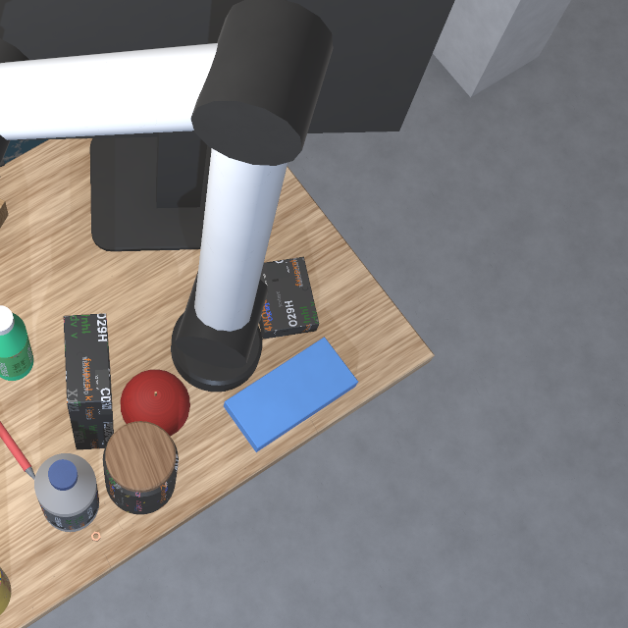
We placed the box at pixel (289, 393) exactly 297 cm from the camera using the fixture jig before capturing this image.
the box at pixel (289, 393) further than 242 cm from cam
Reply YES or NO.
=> YES
